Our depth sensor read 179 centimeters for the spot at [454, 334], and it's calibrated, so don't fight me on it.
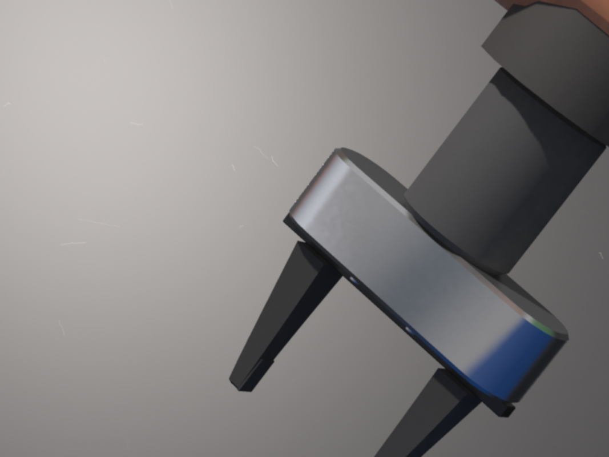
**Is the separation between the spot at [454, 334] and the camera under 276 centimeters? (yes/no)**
Yes.

